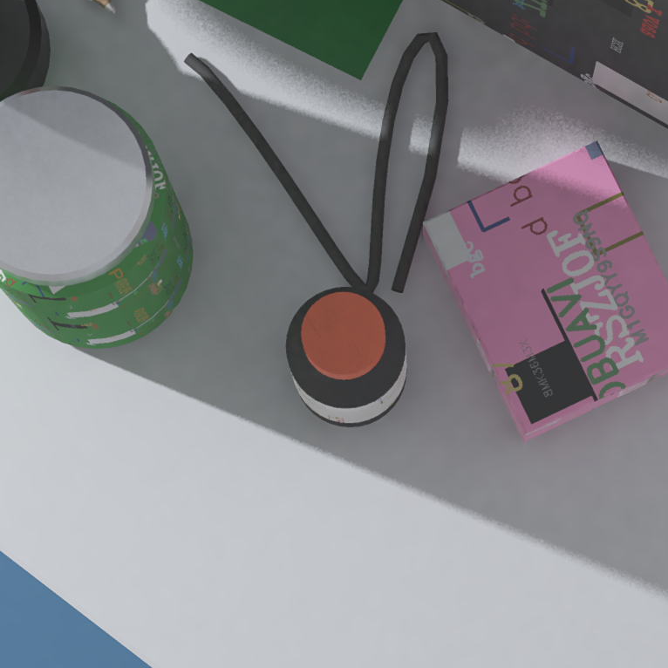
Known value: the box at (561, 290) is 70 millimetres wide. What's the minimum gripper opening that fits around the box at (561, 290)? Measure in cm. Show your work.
Actual size ≈ 7.0 cm (your figure)
No estimate is needed, so the answer is 7.0 cm.
